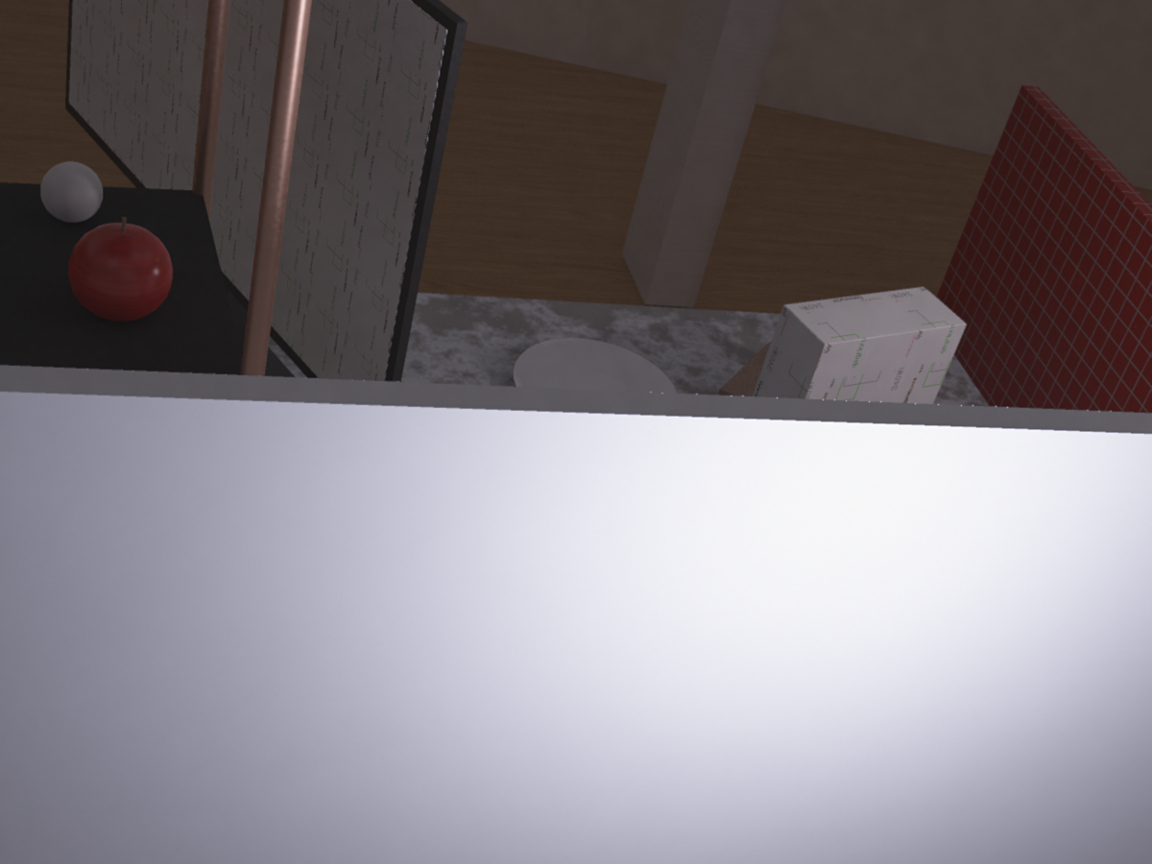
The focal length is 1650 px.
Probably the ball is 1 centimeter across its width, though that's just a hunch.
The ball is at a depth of 108 centimeters.
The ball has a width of 4 centimeters.
